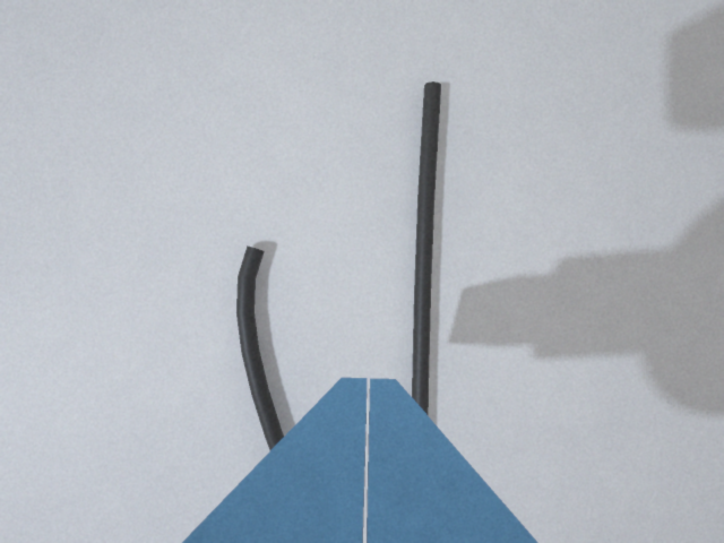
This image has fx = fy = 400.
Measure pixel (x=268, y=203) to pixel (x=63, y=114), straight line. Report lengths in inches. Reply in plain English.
As the crow flies, pixel (x=268, y=203) to pixel (x=63, y=114) is 2.6in.

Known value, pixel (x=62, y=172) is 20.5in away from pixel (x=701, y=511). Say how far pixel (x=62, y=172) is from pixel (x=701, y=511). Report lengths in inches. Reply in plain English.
Taking depth into account, pixel (x=62, y=172) and pixel (x=701, y=511) are 20.5in apart.

